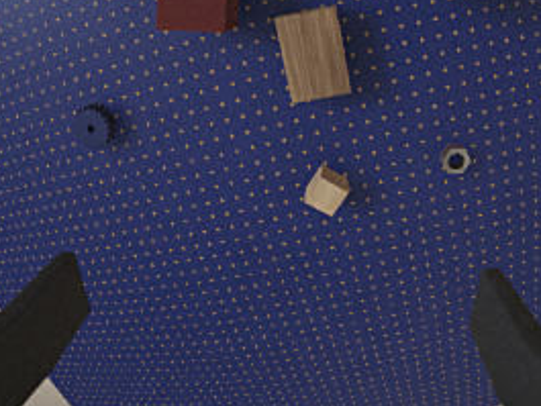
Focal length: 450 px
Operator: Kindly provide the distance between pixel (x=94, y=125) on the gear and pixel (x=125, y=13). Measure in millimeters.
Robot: 114
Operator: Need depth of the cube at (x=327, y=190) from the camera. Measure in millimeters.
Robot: 413
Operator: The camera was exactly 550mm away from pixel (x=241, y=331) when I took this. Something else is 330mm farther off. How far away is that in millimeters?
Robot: 880
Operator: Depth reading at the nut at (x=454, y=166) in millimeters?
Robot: 409
